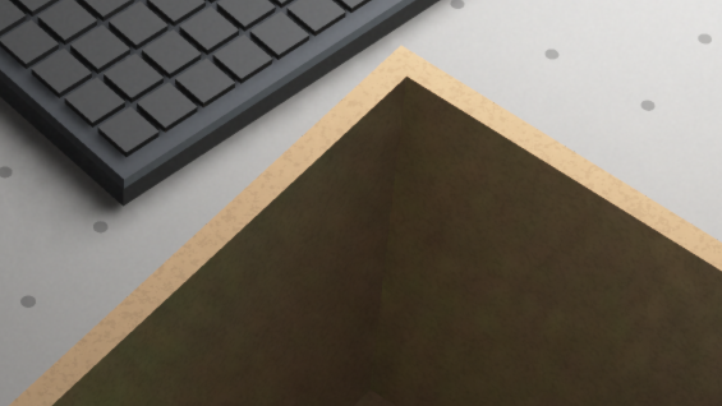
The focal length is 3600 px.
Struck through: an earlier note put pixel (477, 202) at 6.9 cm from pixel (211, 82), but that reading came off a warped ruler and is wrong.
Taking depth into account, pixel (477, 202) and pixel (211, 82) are 20.9 cm apart.
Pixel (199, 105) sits 135.1 cm from the camera.
